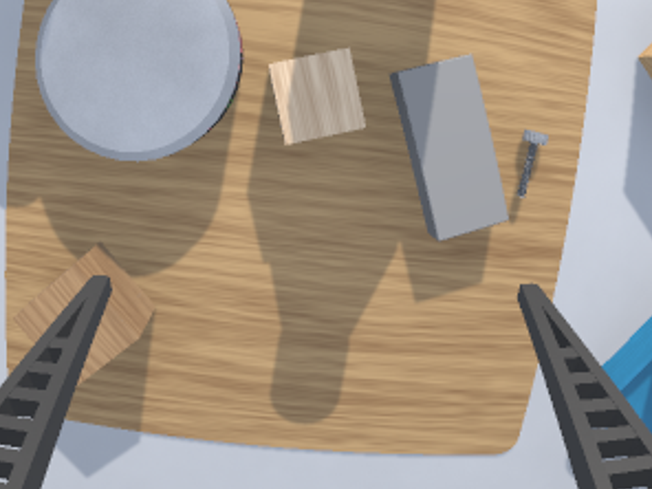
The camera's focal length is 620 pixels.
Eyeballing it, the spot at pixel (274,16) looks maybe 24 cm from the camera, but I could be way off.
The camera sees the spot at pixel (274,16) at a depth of 25.9 cm.
